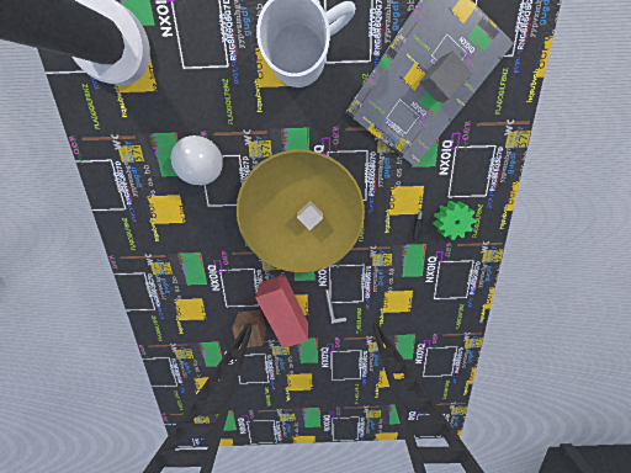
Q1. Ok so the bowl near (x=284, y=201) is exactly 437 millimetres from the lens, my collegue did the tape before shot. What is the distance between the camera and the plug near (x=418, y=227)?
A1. 448 millimetres

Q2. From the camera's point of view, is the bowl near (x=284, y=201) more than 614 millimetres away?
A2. no

